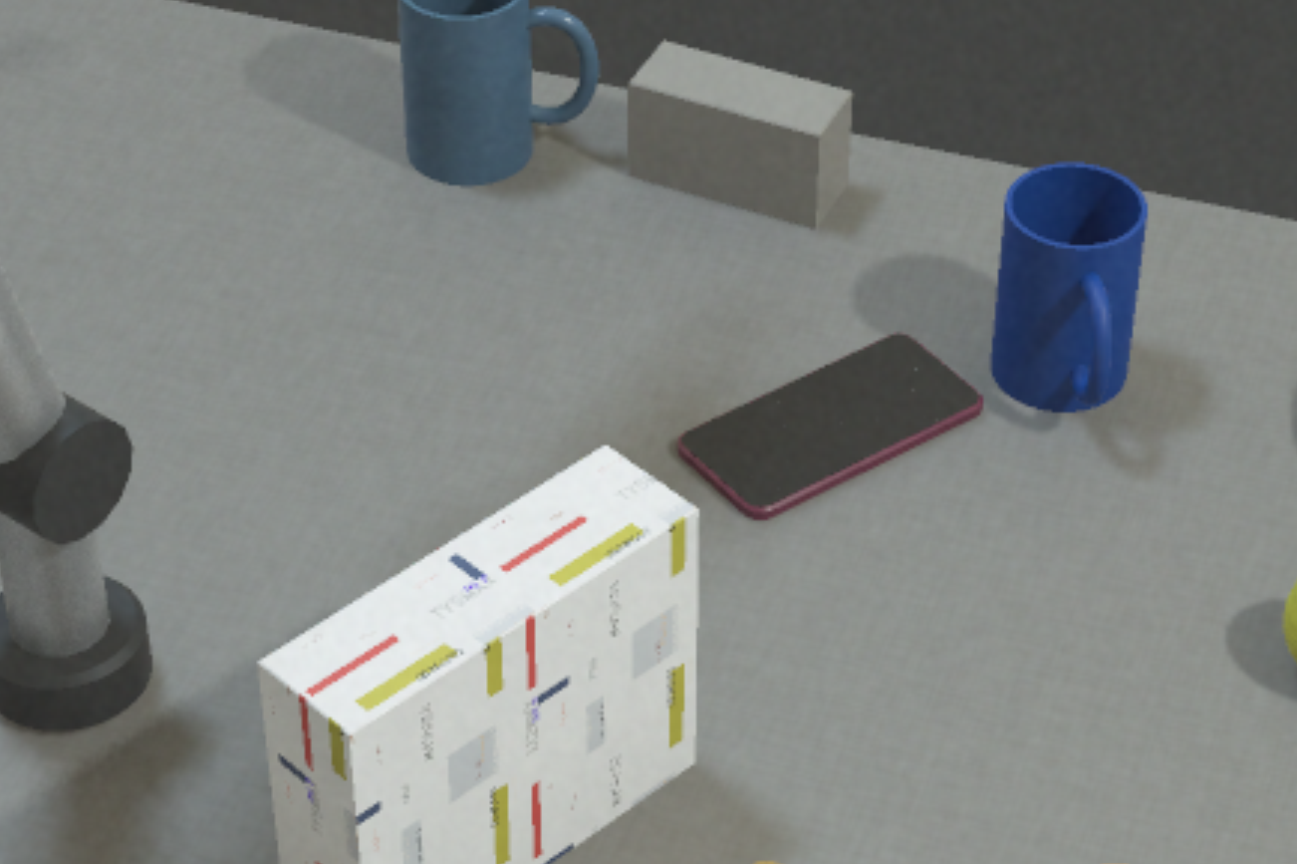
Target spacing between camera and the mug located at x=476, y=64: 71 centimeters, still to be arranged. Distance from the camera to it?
Roughly 180 centimeters.
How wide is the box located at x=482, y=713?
Looks like 21 centimeters.
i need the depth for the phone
The camera is 170 centimeters from the phone.
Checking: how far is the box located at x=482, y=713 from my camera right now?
Looks like 140 centimeters.
